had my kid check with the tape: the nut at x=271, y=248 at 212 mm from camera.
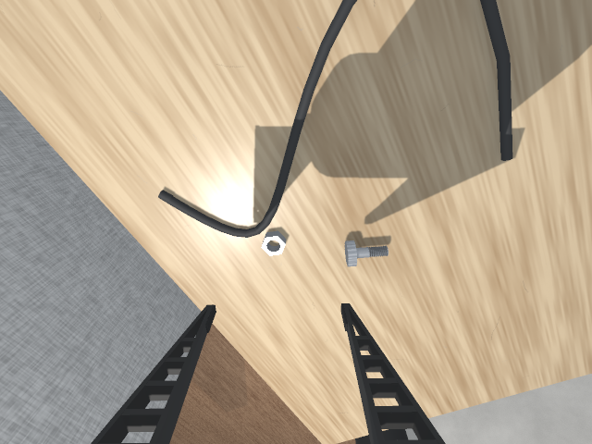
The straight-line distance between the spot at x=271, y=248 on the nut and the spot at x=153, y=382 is 116 mm.
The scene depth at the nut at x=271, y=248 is 212 mm.
